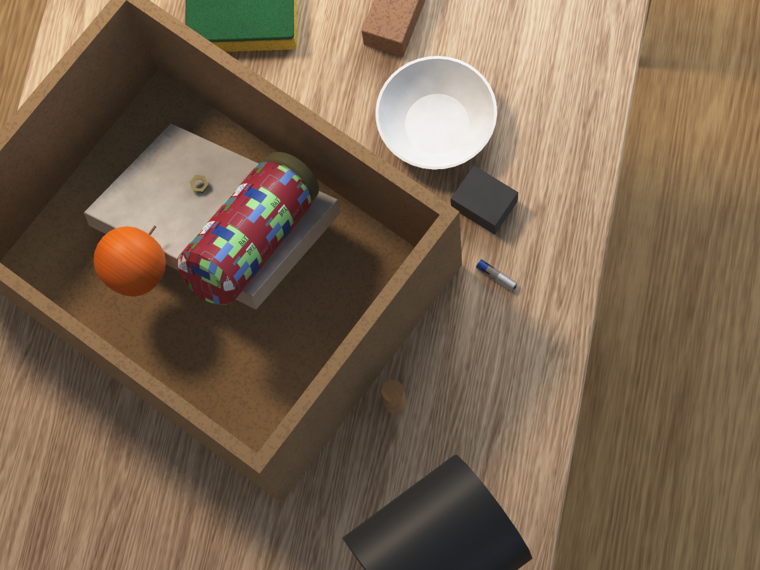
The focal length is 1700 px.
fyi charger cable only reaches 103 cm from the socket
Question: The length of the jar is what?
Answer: about 16 cm

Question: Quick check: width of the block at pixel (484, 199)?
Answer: about 6 cm

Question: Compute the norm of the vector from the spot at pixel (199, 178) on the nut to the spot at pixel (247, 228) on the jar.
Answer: about 14 cm

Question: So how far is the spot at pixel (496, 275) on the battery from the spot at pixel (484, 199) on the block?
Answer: about 8 cm

